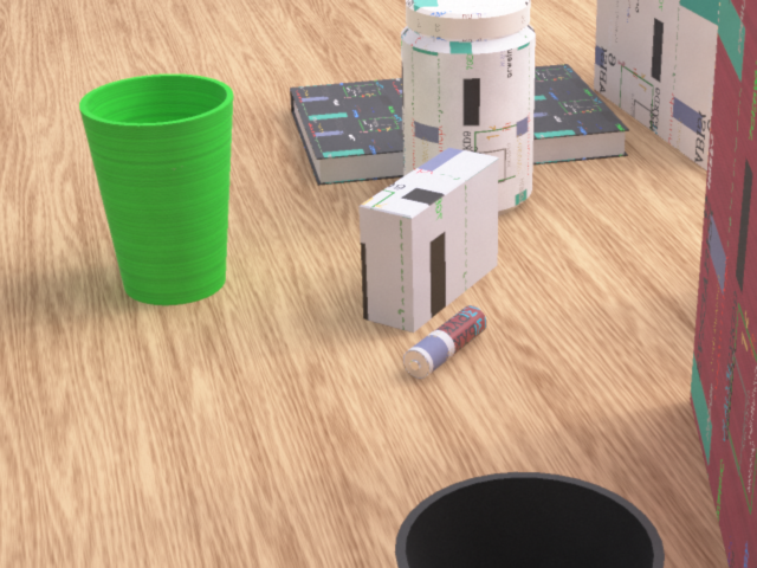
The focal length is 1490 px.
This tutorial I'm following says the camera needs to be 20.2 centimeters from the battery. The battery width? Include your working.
Distance ~ 66.9 cm
Opposite edges: (435, 329), (453, 352)
Size in the image = sqrt((453 - 435)**2 + (352 - 329)**2) = 29 px
Physical size = distance * size in the image / focal length = 66.9 * 29 / 1490 = 1.3 cm
